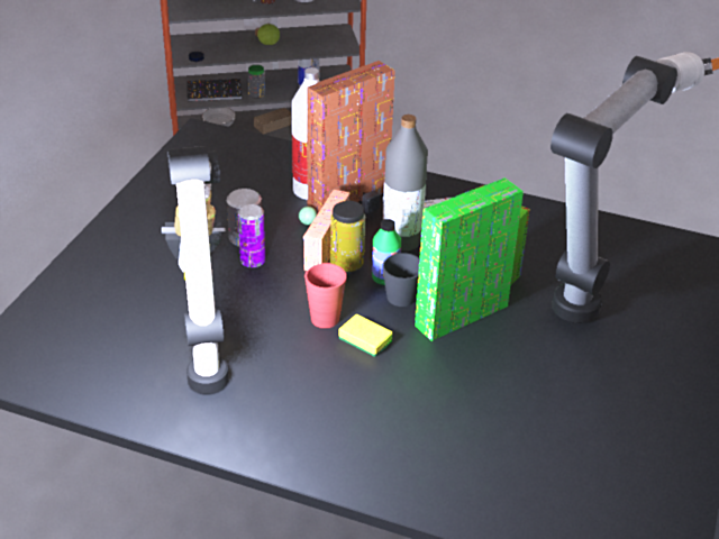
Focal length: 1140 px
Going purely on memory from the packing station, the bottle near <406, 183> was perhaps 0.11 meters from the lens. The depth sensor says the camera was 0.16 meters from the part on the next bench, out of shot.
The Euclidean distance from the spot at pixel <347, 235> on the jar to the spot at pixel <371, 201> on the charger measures 0.24 meters.
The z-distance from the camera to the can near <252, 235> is 2.39 meters.
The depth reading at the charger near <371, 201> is 2.59 meters.
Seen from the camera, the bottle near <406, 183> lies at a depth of 2.39 meters.
